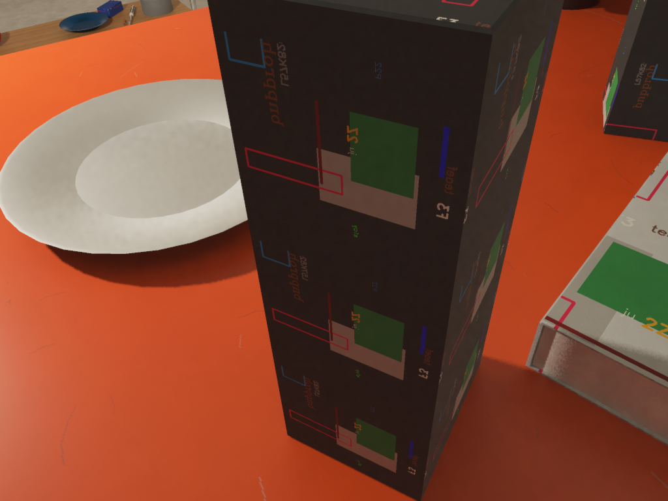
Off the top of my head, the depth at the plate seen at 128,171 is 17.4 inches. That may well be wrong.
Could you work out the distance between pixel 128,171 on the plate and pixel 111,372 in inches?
7 inches.
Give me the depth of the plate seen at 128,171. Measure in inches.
16.5 inches.
